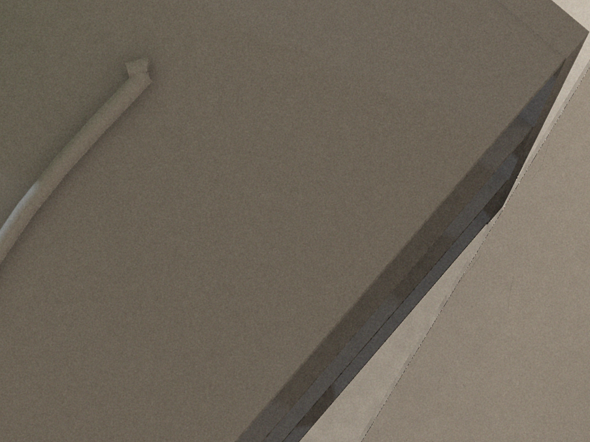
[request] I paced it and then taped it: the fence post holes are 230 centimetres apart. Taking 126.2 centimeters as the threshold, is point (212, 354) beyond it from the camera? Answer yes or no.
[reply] no
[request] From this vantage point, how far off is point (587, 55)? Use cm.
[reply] 157.4 centimeters
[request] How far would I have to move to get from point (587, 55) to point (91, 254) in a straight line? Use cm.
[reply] 56.7 centimeters
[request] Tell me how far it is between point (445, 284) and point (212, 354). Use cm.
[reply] 51.2 centimeters
